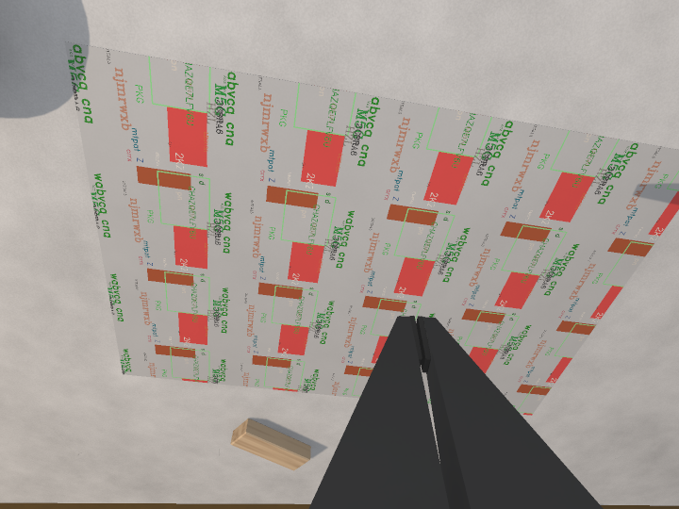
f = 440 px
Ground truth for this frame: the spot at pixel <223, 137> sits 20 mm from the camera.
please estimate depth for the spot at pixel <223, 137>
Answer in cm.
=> 20 mm can't be right. It looks like about 20.2cm.
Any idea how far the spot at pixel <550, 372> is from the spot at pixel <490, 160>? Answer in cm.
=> 17.2cm
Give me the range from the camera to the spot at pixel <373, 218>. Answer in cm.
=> 22.8cm
